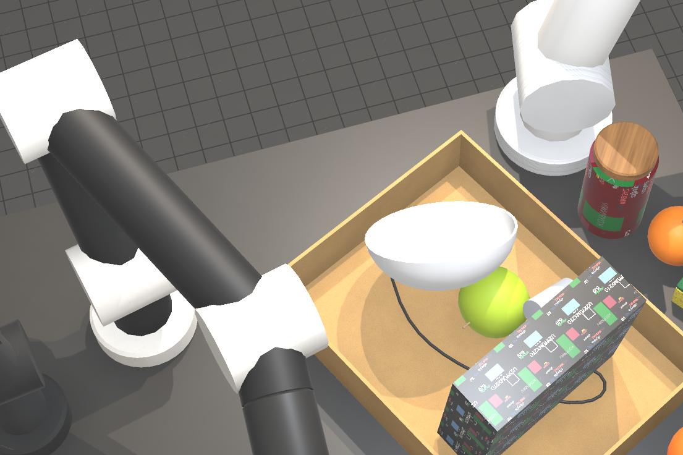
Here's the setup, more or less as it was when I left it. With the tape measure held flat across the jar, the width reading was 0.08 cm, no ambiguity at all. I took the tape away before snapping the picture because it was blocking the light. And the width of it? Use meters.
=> I think there's been a mix-up: it looks like 0.08 m, not 0.08 cm.
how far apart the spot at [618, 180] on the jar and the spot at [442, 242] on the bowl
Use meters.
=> 0.22 m
